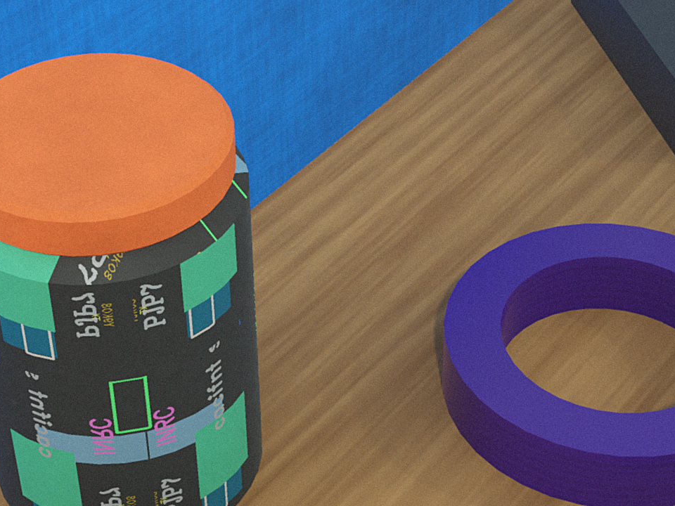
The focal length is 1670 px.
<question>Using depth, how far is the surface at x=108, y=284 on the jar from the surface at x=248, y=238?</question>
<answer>5.1 cm</answer>
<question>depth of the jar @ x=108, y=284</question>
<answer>43.4 cm</answer>
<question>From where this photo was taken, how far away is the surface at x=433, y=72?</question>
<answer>71 cm</answer>
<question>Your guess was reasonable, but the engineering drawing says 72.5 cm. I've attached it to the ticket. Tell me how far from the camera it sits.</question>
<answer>72.5 cm</answer>
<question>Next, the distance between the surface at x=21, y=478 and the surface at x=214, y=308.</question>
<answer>8.8 cm</answer>
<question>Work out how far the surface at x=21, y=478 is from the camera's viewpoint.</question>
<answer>50.6 cm</answer>
